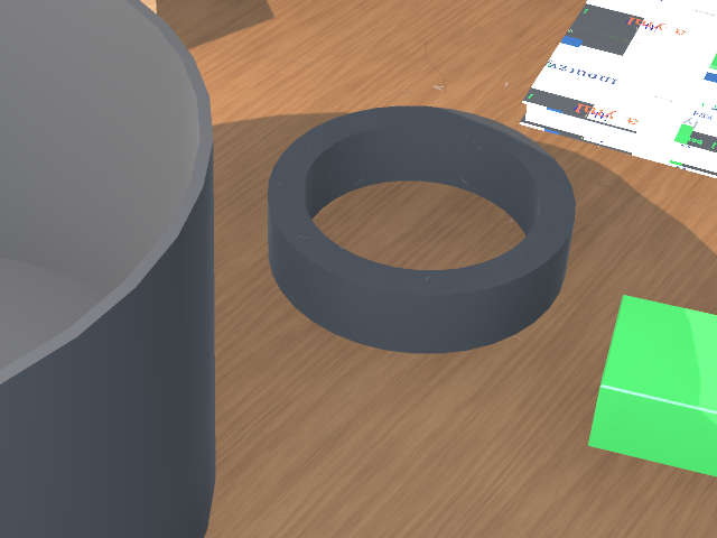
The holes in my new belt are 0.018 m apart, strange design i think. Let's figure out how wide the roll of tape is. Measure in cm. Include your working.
Distance from the camera ≈ 45.0 cm
Opposite edges: (268, 229), (573, 229)
Apparent size = 573 - 268 = 305 px
Focal length ≈ 1440 px
Physical size = distance from the camera * apparent size / focal length = 45.0 * 305 / 1440 = 9.5 cm
